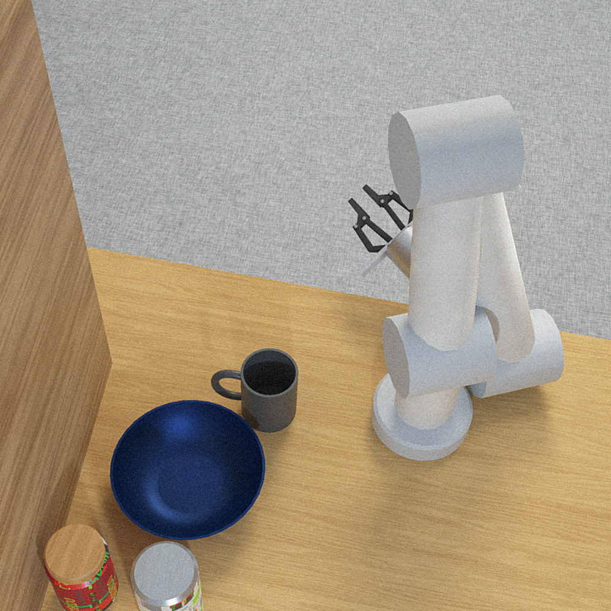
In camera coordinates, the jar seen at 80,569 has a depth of 0.983 m.
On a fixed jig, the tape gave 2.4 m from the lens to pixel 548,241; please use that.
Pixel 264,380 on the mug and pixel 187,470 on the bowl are 0.145 m apart.
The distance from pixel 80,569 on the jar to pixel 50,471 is 0.11 m.
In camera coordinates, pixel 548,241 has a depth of 2.4 m.
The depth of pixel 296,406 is 1.198 m.
